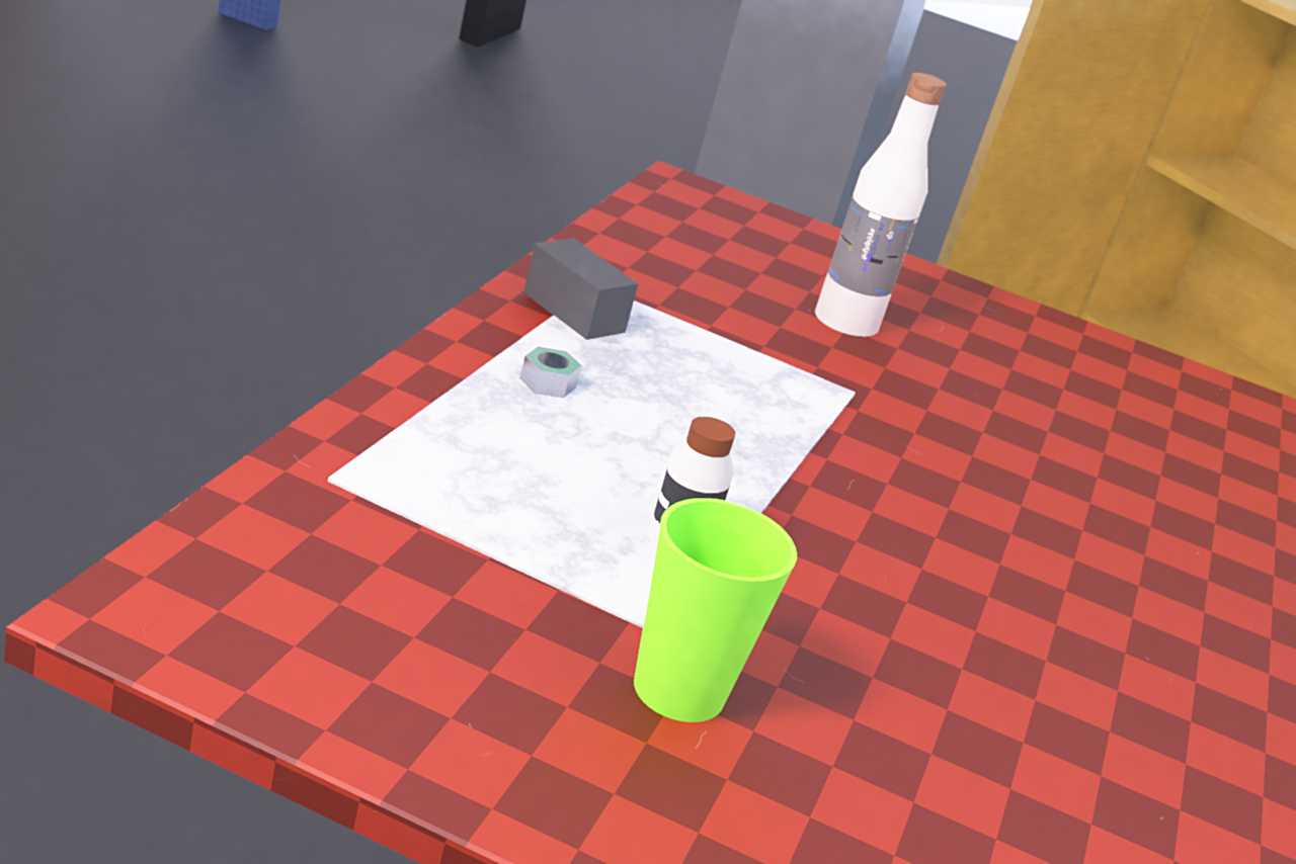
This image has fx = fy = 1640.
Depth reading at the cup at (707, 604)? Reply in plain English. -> It's about 88.6 cm away.
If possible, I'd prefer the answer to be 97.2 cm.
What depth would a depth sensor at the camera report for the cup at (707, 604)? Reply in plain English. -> 88.6 cm or so.
